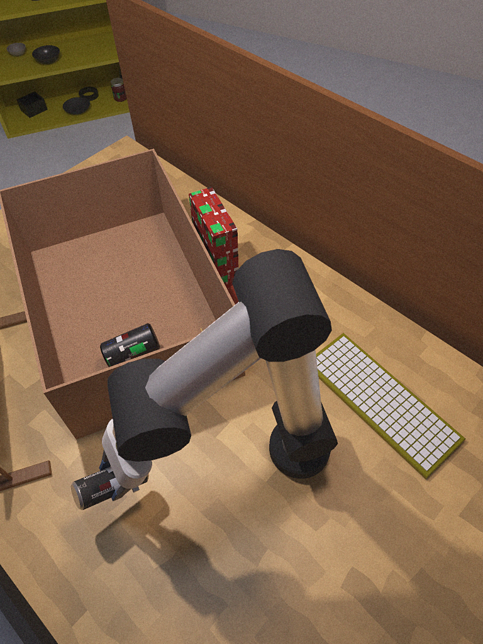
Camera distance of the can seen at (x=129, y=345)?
1169 mm or so.

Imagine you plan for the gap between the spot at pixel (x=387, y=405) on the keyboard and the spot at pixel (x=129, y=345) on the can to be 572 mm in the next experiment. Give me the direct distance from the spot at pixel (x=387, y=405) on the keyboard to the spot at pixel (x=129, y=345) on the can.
About 586 mm apart.

